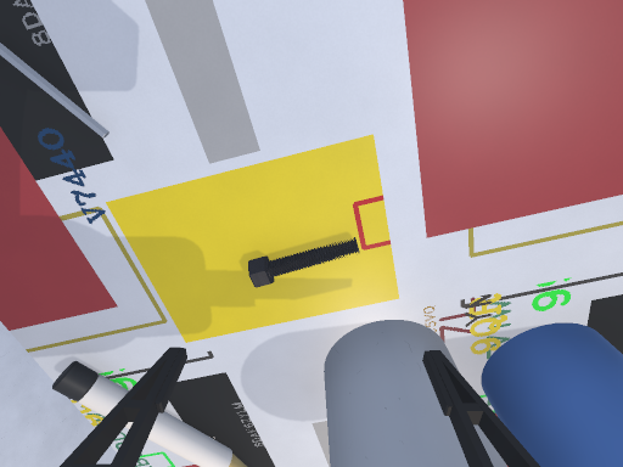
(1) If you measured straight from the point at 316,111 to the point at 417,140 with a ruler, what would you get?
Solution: About 1.6 inches.
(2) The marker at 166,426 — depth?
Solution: About 7.5 inches.
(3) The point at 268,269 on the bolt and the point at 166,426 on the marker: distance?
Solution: About 4.9 inches.
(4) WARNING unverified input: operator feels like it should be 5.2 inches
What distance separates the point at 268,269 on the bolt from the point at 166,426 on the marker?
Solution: About 4.9 inches.
